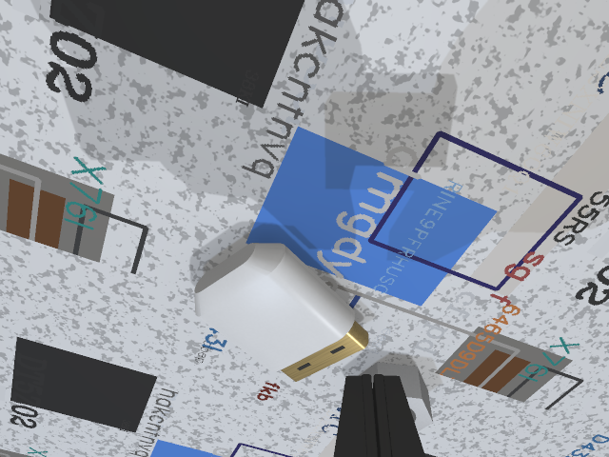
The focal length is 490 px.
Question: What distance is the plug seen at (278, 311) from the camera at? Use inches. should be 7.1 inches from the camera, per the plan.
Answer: 5.7

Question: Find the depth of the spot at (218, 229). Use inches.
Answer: 5.7

